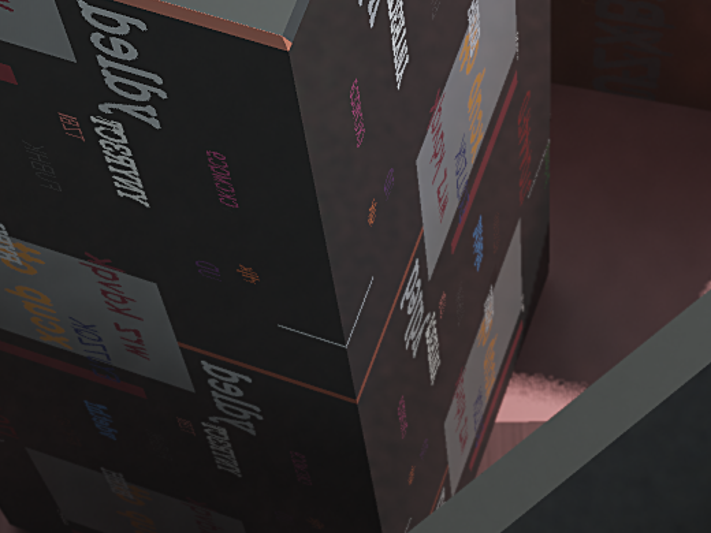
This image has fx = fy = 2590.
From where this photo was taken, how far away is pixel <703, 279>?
16.9 inches
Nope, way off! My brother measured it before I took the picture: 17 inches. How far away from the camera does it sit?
17 inches
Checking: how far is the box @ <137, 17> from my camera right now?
8.6 inches
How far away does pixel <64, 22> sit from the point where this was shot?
8.9 inches
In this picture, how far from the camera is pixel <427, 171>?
11.6 inches
